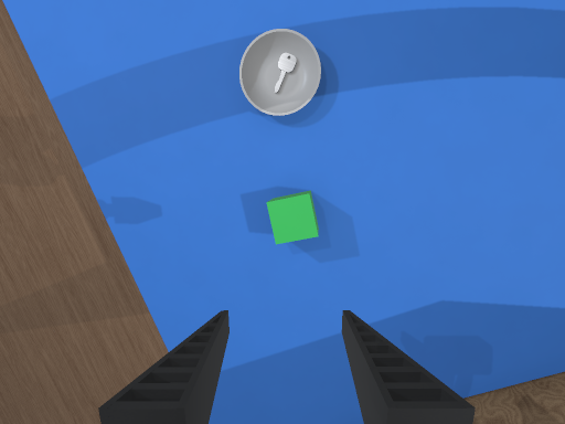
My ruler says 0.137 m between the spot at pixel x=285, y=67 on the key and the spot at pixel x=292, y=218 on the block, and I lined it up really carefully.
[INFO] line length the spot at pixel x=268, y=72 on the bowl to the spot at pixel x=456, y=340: 0.315 m
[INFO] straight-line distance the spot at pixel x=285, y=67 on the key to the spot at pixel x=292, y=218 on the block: 0.137 m
